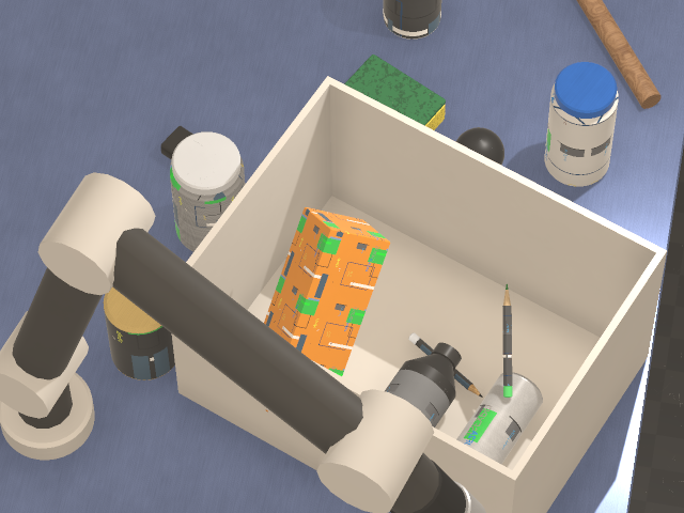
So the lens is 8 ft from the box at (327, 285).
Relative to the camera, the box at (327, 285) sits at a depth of 8 ft.
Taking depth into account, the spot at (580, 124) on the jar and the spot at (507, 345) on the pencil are 0.7 ft apart.
